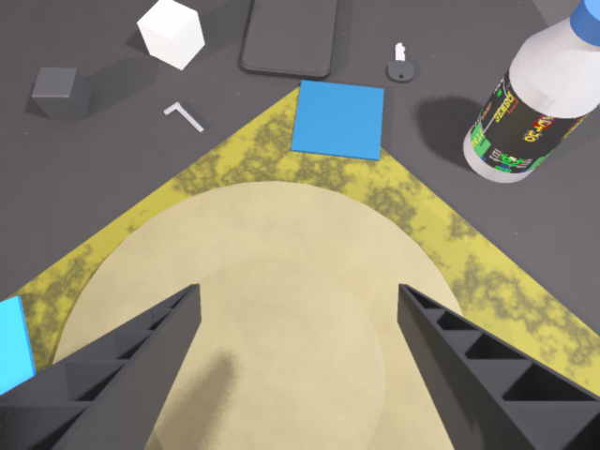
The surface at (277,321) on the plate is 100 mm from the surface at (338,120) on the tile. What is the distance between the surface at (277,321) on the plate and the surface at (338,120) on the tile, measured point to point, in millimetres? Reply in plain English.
It comes to 100 mm.
